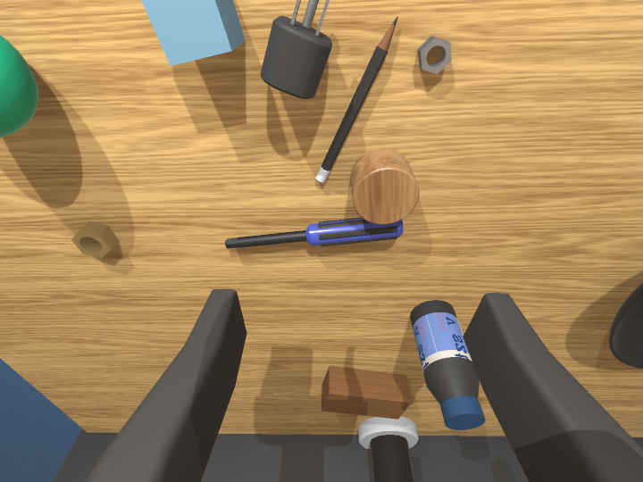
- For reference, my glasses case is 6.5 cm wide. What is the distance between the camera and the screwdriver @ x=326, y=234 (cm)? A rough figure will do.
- Estimated at 25 cm.
